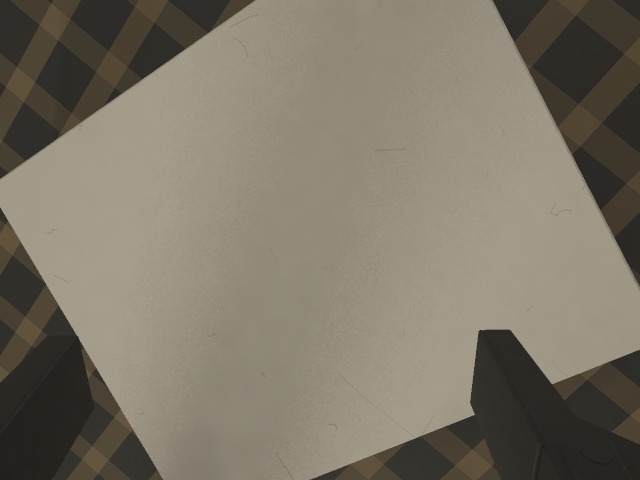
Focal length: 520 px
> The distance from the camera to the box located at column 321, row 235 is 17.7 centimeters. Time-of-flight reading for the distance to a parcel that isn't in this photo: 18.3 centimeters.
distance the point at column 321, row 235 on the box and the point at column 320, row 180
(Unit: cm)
1.9
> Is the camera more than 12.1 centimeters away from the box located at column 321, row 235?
yes
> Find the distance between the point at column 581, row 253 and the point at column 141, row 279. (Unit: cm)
15.2
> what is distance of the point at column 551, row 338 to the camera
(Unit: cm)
16.8
